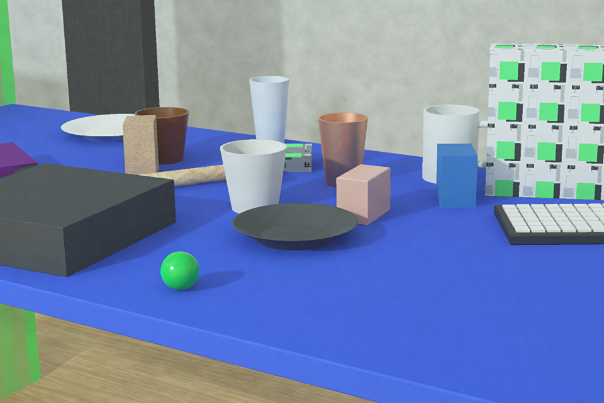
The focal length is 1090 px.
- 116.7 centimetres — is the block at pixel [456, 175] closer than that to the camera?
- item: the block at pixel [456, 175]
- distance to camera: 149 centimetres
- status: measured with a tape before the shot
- No
